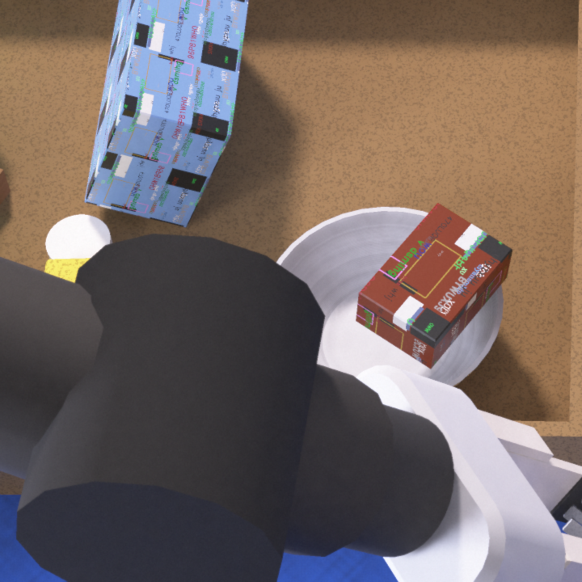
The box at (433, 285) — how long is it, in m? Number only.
0.08
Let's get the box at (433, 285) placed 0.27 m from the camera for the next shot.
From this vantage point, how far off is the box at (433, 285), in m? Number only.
1.29
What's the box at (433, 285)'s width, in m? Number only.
0.06
